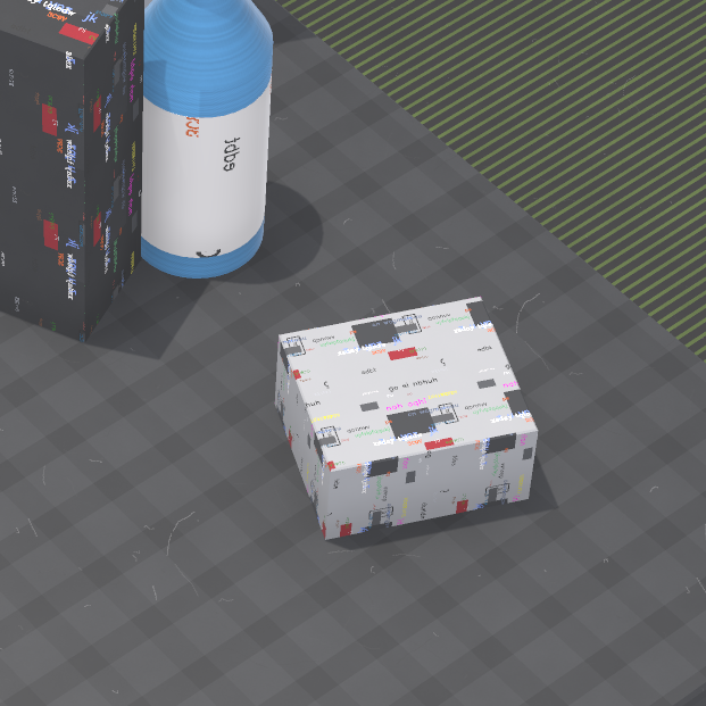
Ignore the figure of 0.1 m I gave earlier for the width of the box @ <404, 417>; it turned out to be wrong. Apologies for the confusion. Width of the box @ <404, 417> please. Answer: 0.11 m
